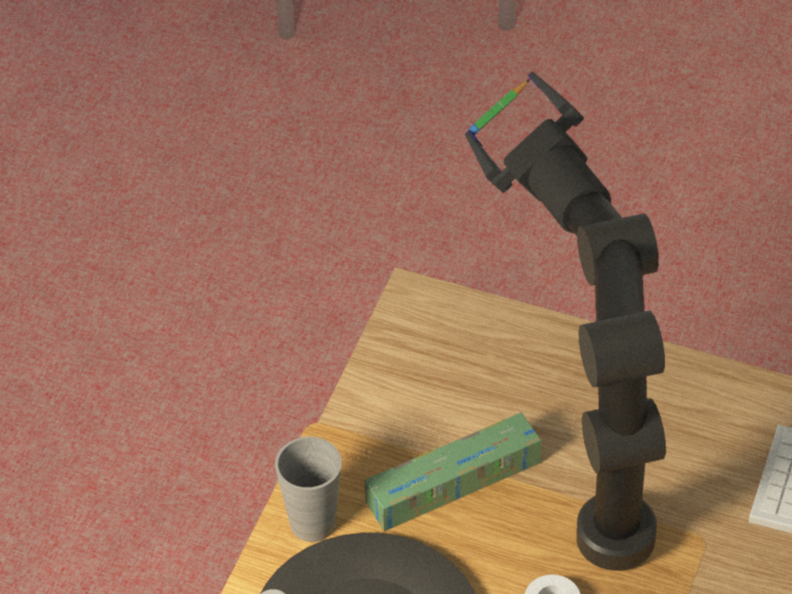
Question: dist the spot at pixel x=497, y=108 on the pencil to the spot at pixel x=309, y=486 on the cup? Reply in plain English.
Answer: Roughly 1.6 feet in a straight line.

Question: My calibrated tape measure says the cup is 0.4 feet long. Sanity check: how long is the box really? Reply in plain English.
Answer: 0.7 feet.

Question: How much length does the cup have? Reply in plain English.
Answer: It's 0.4 feet long.

